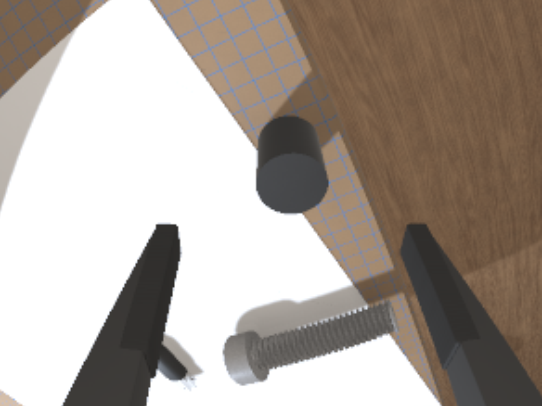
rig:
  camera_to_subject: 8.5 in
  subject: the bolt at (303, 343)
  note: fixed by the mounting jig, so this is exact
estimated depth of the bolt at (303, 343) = 8.5 in
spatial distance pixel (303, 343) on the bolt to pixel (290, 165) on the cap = 4.6 in
